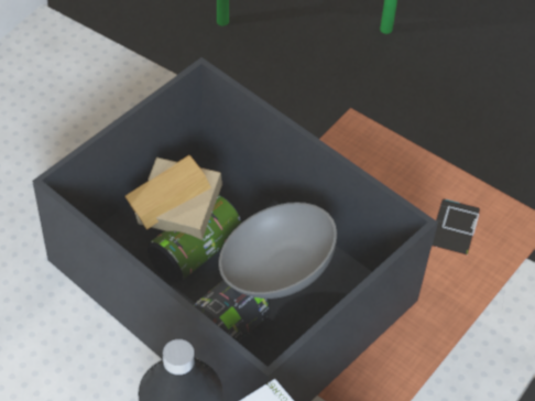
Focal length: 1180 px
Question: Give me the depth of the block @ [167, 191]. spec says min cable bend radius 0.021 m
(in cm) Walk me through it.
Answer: True span ~ 9.9 cm
Edge pixels: (136, 212), (200, 171)
Apparent span = sqrt((200 - 136)**2 + (212 - 171)**2) = 76 px
Depth = focal length * true span / apparent span = 1180 * 9.9 / 76 = 153.7 cm
